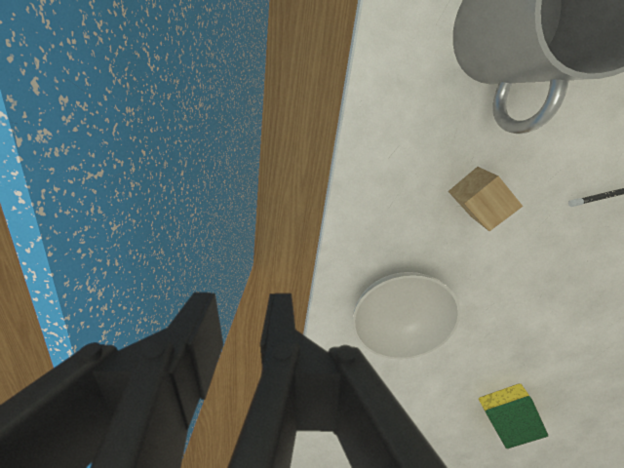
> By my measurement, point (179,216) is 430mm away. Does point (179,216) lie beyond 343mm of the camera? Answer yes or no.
Yes.
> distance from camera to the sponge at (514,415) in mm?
435mm.
